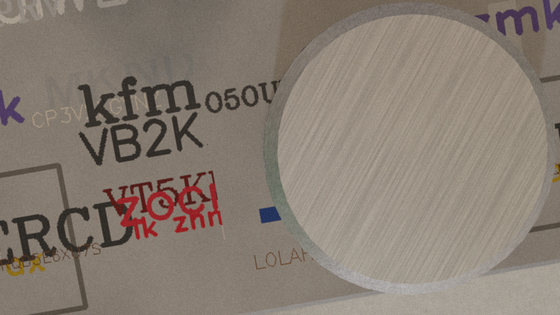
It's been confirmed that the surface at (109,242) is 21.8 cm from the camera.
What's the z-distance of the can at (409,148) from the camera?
18.6 cm
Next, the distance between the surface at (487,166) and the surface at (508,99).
1.7 cm
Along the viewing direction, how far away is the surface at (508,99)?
18.6 cm
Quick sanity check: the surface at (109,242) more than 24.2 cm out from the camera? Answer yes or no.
No
